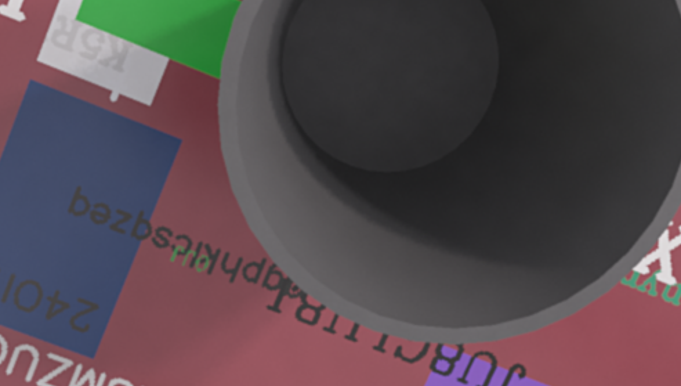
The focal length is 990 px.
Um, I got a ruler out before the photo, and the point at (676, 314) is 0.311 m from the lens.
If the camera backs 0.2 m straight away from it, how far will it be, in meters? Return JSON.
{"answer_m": 0.511}

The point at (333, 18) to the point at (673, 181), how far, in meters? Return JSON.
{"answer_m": 0.108}

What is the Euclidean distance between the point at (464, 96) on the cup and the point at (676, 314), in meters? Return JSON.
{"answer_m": 0.097}

